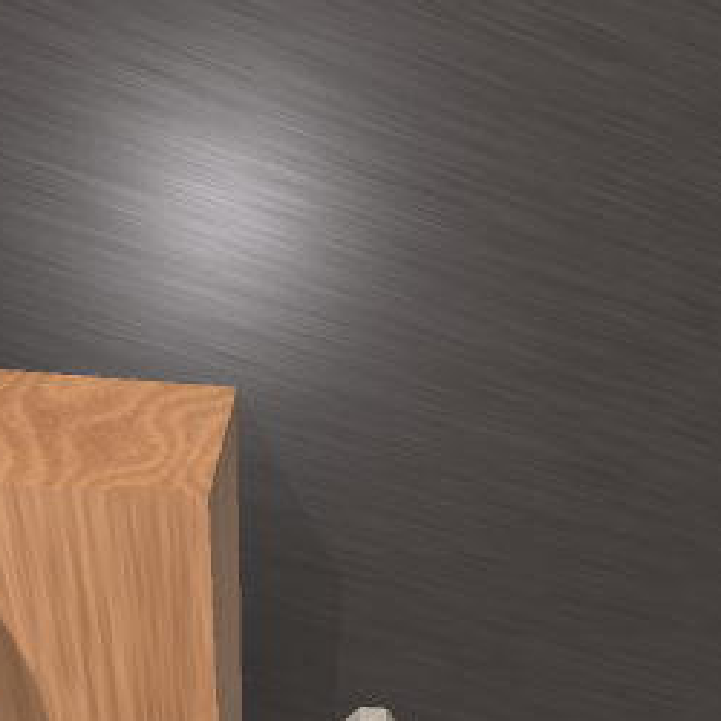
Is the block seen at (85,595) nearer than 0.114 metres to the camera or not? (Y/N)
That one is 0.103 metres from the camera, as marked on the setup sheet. Y
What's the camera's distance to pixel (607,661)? 0.139 metres from the camera.
